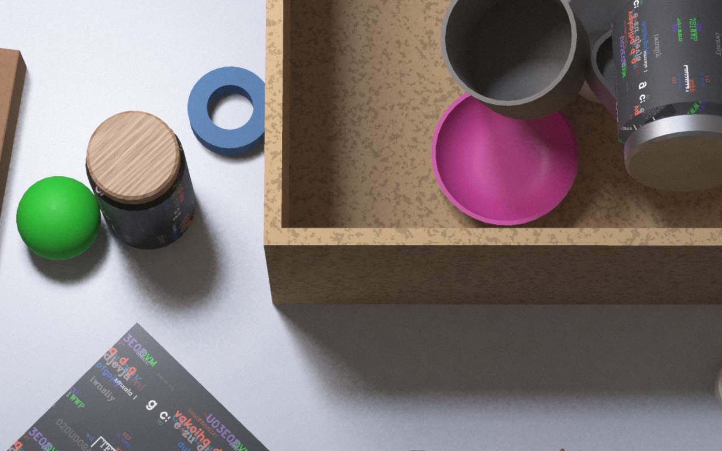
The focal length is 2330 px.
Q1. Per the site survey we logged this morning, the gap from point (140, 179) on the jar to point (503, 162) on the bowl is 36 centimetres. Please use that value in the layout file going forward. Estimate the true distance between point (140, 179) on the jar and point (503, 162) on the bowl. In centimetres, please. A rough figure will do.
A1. 36

